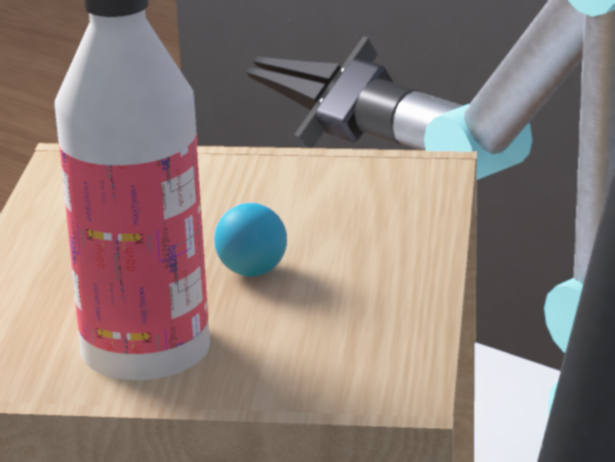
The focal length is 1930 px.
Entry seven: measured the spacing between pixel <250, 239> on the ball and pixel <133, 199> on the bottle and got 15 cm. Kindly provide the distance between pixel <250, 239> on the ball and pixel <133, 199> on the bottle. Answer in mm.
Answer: 150 millimetres
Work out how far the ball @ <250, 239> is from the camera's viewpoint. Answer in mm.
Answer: 1229 millimetres
